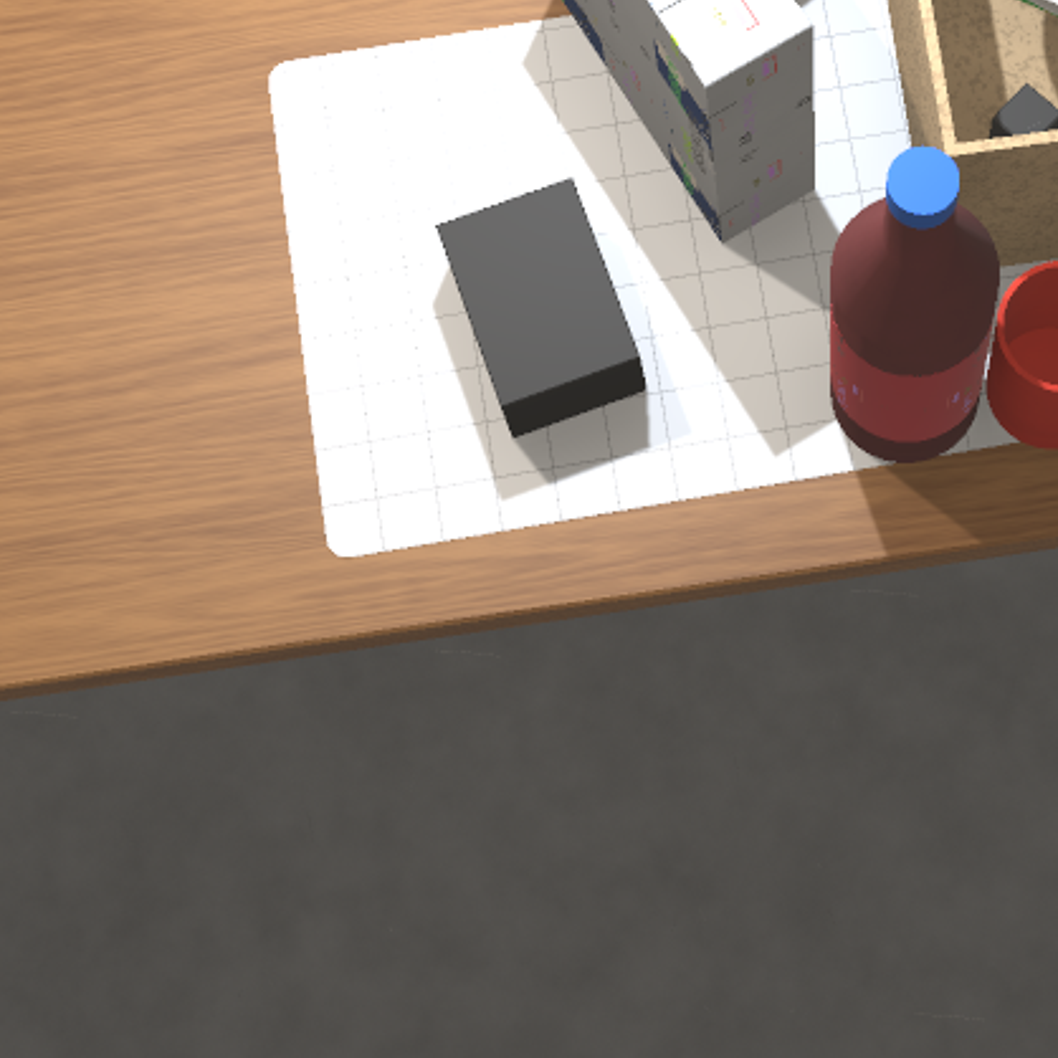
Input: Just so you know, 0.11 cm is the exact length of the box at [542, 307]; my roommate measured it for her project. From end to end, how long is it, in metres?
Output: I think there's been a mix-up: it looks like 0.11 m, not 0.11 cm.
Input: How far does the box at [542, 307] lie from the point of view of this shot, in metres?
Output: The camera is 1.42 m from the box at [542, 307].
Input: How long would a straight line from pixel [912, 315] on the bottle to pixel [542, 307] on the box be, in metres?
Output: Around 0.24 m, point to point.
